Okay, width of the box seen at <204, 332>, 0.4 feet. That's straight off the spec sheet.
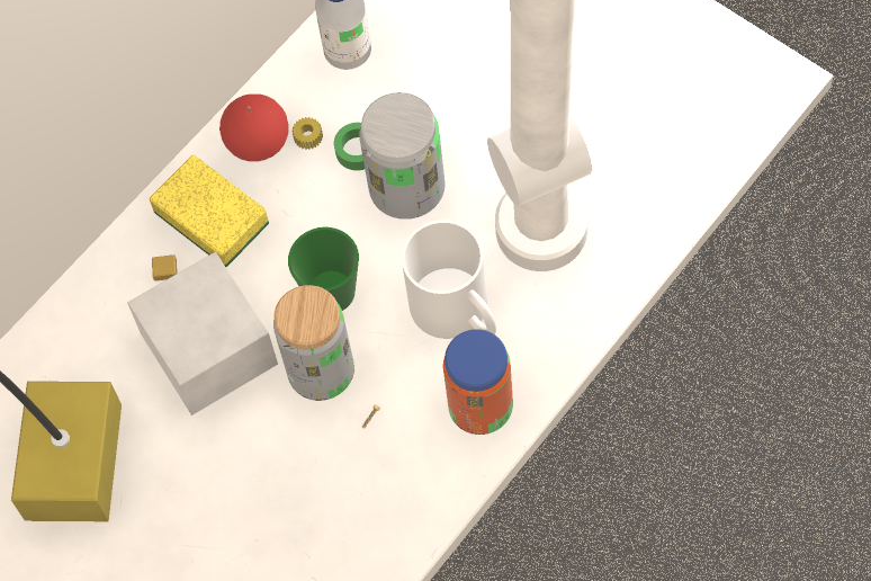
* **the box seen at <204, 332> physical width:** 0.4 feet
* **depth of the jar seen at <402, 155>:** 8.6 feet
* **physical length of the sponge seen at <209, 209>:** 0.4 feet
